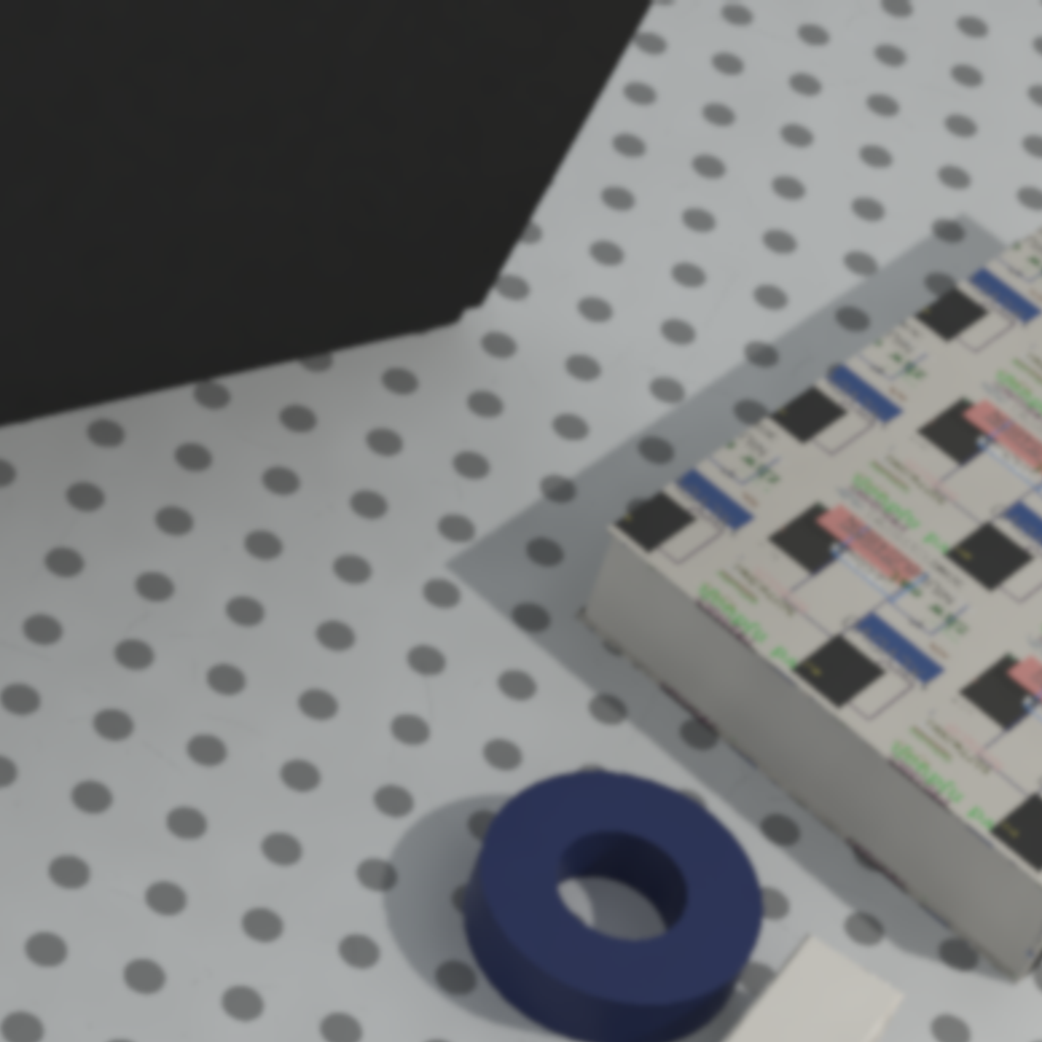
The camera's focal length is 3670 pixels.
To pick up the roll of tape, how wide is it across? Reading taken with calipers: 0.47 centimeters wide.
Roughly 6.7 centimeters. The 0.47 centimeters figure must have the wrong number or unit.
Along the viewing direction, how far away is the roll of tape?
85.6 centimeters
